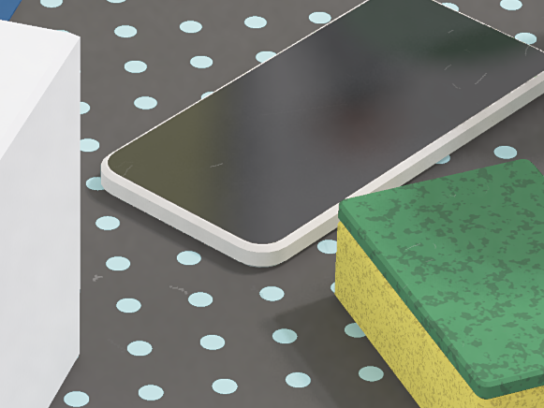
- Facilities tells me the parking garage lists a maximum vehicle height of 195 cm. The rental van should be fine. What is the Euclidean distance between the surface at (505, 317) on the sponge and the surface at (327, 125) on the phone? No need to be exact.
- 14 cm
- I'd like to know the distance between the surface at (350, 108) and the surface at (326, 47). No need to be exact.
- 4 cm
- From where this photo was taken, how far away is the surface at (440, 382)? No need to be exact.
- 112 cm
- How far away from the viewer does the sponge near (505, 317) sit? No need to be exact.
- 112 cm
